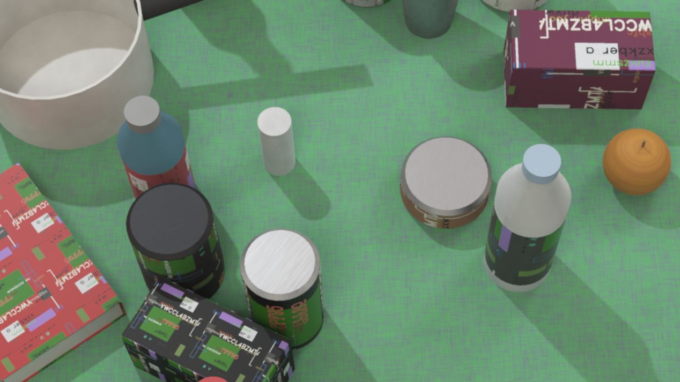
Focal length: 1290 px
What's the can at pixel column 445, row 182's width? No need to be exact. 8 cm
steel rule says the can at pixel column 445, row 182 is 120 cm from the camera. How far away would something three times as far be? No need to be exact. 360 cm
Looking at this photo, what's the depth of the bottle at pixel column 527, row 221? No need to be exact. 107 cm
